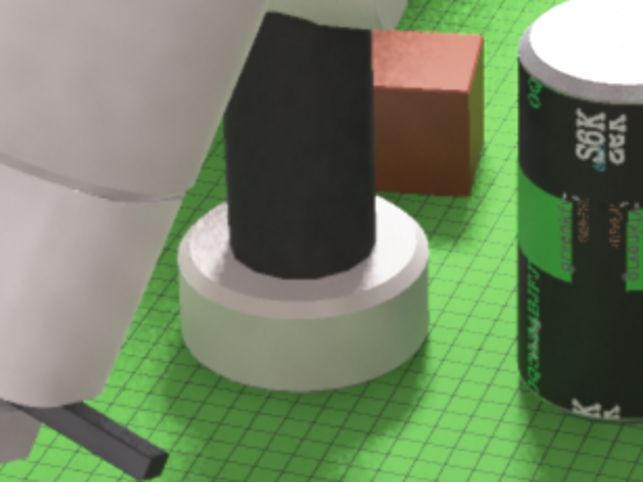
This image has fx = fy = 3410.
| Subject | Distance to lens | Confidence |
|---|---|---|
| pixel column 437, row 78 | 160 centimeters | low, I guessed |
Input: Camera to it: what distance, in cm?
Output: 117.7 centimeters
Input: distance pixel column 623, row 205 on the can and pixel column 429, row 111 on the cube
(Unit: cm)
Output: 16.5 centimeters
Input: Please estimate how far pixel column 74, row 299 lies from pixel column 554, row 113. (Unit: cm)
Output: 34.9 centimeters
